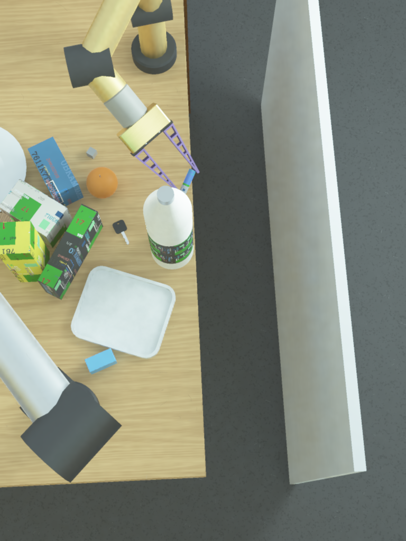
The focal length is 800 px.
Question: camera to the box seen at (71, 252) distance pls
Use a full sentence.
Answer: The box seen at (71, 252) is at a depth of 5.1 ft.

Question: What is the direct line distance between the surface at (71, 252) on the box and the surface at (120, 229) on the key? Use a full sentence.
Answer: Between the surface at (71, 252) on the box and the surface at (120, 229) on the key, the distance is 0.5 ft.

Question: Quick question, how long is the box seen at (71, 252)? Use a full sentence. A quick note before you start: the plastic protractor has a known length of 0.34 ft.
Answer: Along its longest axis, the box seen at (71, 252) measures 0.6 ft.

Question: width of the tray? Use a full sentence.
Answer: The width across the tray works out to 0.6 ft.

